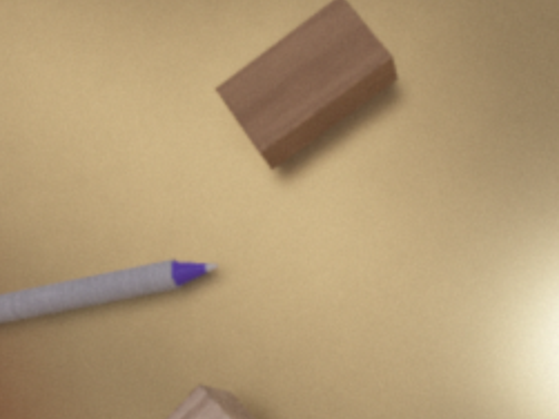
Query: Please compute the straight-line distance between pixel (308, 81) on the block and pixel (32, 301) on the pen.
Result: 119 millimetres
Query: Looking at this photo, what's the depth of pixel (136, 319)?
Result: 242 millimetres
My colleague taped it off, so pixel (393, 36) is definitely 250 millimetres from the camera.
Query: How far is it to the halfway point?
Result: 125 millimetres
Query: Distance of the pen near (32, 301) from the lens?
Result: 244 millimetres
